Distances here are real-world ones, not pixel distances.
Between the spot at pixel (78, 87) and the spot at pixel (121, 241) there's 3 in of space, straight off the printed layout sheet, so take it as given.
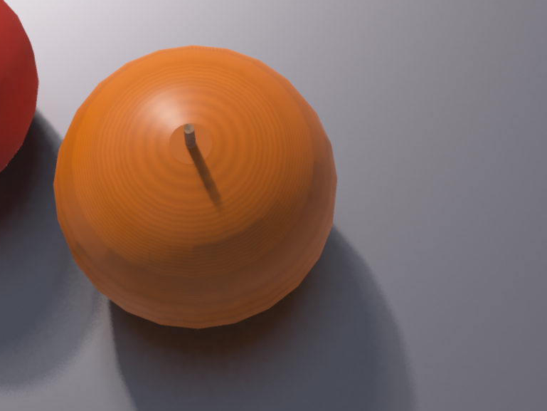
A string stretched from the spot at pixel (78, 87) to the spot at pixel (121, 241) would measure 3 in.
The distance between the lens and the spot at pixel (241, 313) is 17 in.
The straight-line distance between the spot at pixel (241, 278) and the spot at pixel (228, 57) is 2 in.
